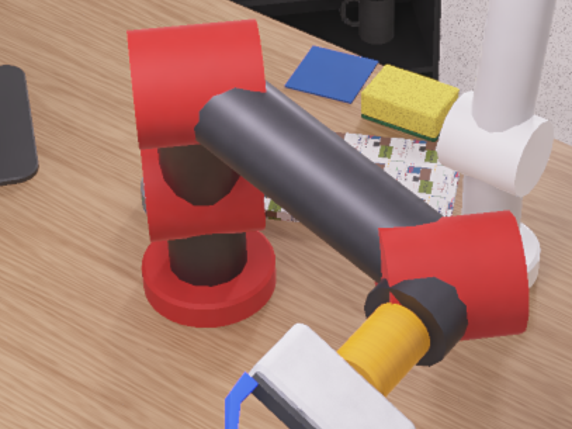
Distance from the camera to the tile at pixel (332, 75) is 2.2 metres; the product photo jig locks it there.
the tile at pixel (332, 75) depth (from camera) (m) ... 2.2
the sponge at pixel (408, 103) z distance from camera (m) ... 2.1
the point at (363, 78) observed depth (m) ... 2.19
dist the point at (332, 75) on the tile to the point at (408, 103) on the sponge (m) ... 0.14
